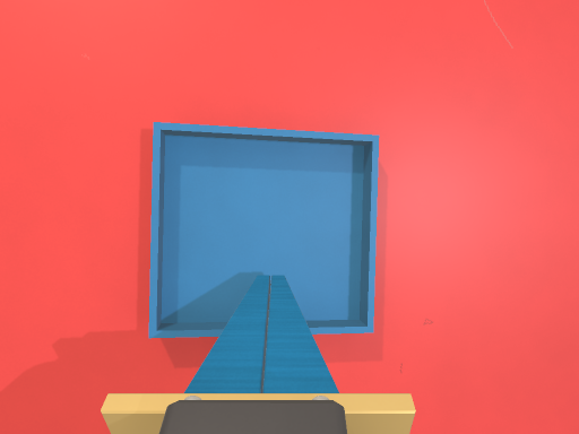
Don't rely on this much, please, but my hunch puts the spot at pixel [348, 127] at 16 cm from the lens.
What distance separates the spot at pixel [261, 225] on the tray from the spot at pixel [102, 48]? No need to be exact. about 11 cm
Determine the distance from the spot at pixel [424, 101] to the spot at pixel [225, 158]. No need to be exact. about 10 cm
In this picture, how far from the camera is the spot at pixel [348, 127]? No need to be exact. about 18 cm
